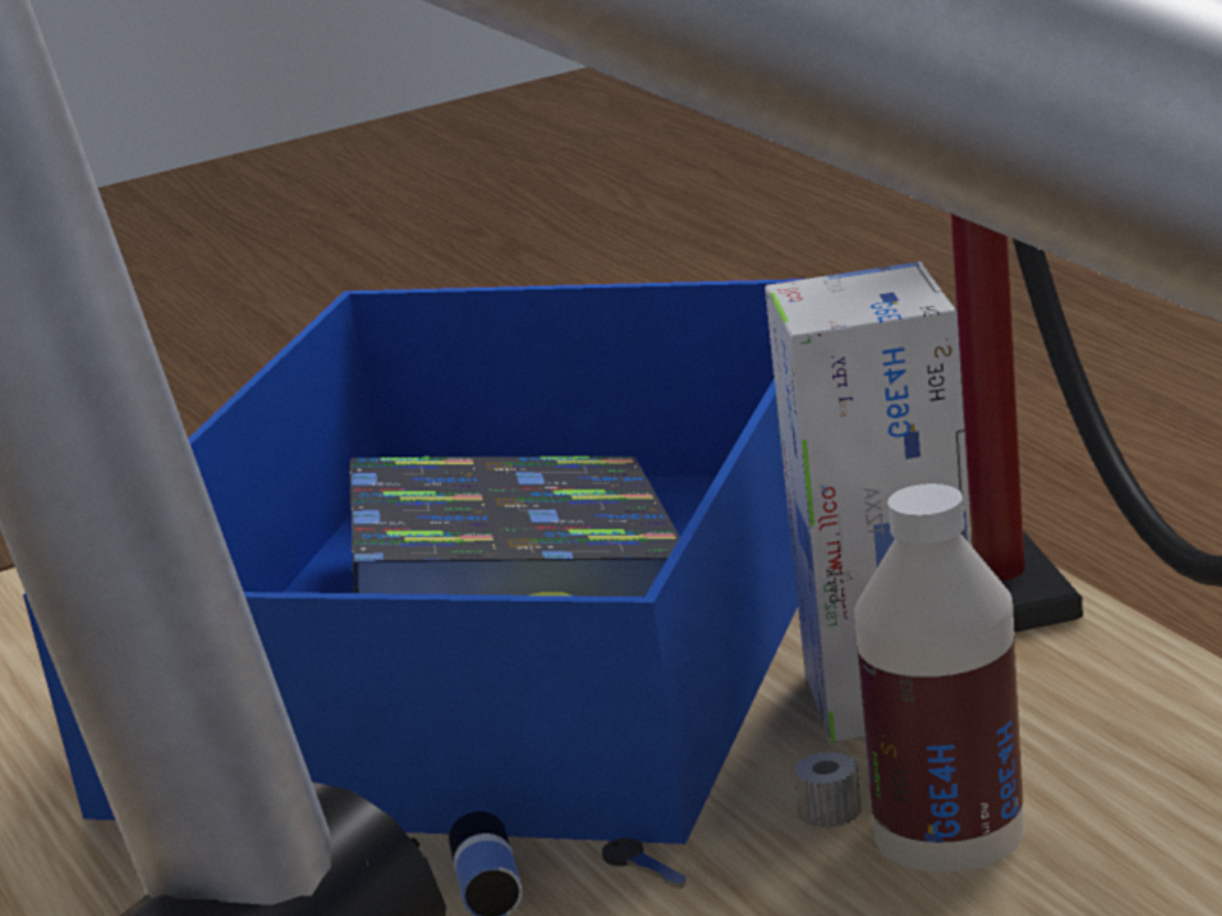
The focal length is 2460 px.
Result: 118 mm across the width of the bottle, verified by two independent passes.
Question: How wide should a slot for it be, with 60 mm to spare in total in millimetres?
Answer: 178 mm.

